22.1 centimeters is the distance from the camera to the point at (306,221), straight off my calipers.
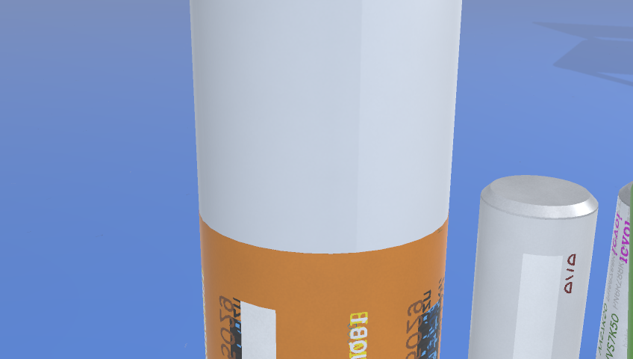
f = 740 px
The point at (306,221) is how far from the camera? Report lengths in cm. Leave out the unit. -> 22.1
